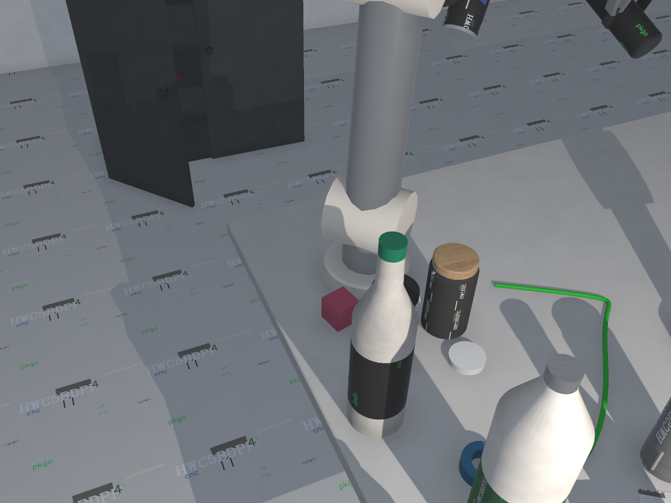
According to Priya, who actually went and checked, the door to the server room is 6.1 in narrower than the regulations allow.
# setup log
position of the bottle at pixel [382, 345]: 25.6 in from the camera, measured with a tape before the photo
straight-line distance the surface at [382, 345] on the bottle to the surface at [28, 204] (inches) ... 64.3
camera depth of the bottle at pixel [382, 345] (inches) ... 25.6
